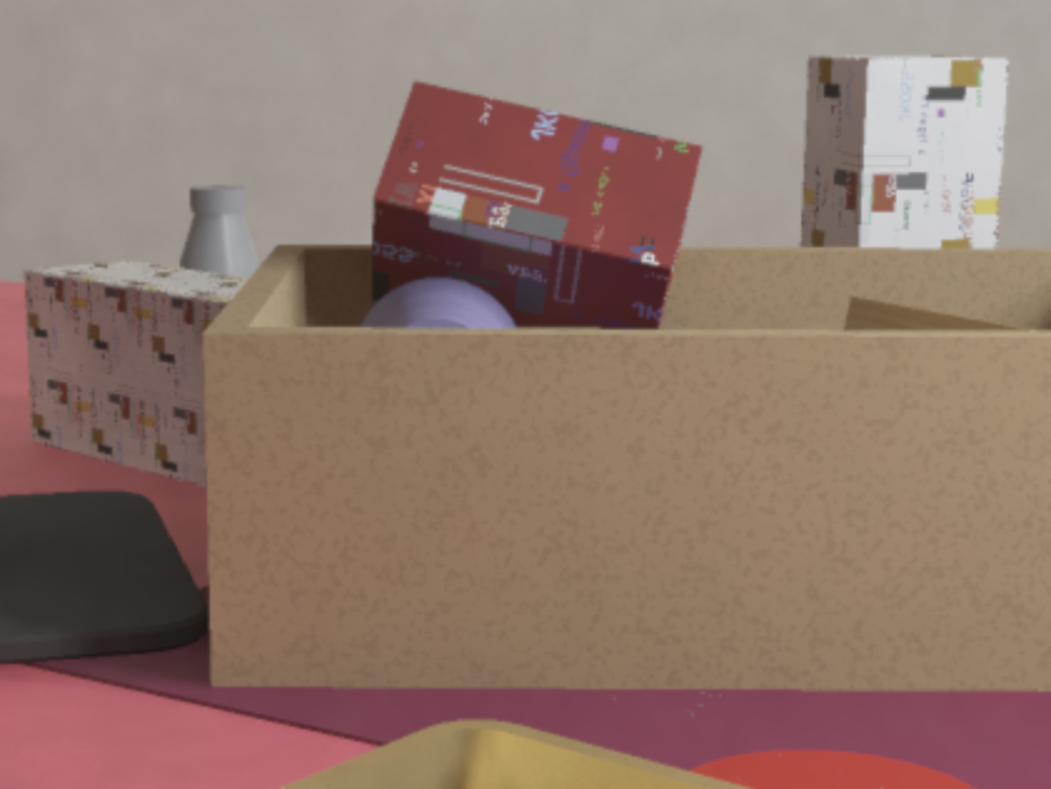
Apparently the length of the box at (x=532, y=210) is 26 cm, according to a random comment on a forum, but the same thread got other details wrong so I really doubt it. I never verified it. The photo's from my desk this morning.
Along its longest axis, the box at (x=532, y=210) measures 12.3 cm.
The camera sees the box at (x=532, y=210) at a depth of 81.5 cm.
